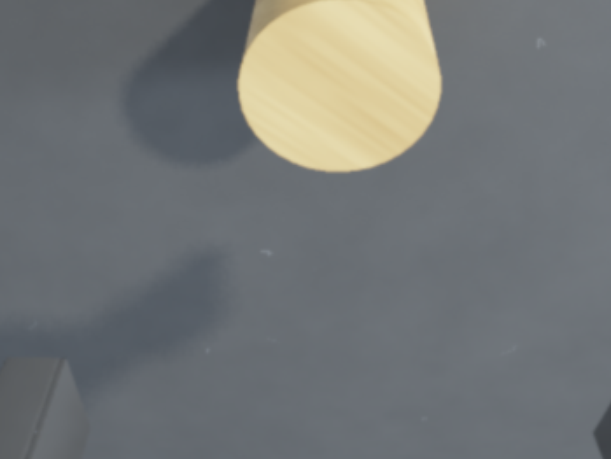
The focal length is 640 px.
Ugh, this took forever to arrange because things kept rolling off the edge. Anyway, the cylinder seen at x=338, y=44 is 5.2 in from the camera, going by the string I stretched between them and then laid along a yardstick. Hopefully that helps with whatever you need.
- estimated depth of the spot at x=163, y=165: 9.2 in.
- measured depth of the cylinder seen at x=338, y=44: 5.2 in.
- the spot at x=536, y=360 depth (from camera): 12.2 in.
